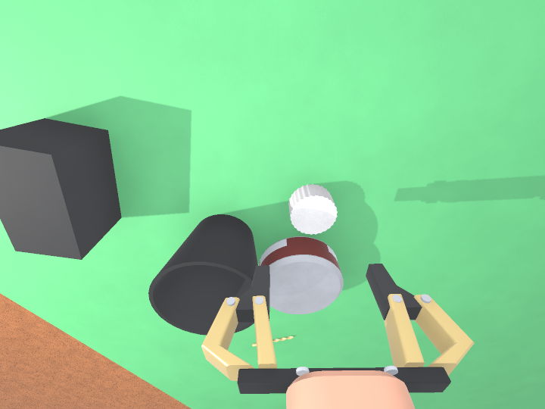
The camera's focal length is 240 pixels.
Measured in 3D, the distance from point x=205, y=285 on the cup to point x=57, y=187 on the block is 139 millimetres.
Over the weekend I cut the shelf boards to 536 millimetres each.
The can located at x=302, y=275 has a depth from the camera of 223 millimetres.
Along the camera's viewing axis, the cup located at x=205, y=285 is 230 millimetres out.
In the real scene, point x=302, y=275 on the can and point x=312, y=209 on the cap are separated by 66 millimetres, point to point.
